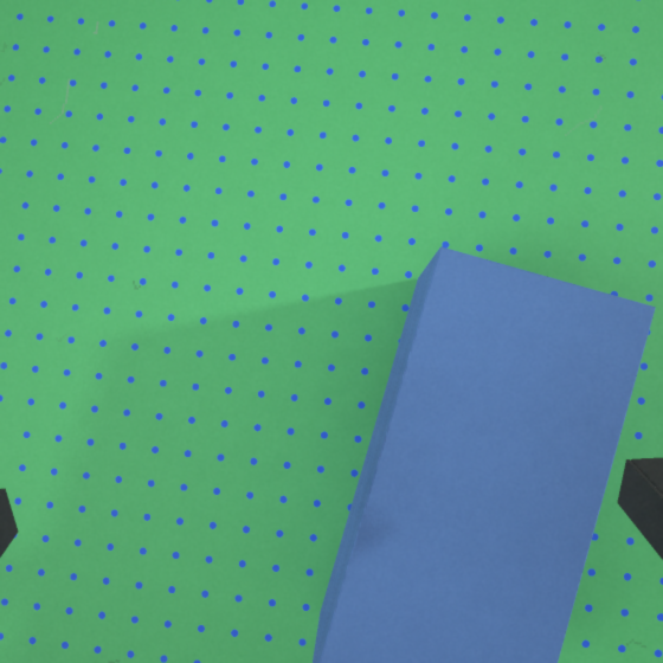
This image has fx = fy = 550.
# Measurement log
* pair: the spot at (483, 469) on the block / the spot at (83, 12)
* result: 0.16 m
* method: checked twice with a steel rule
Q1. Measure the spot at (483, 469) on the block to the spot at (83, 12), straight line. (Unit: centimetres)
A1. The segment joining the spot at (483, 469) on the block and the spot at (83, 12) has a length of 16 cm.

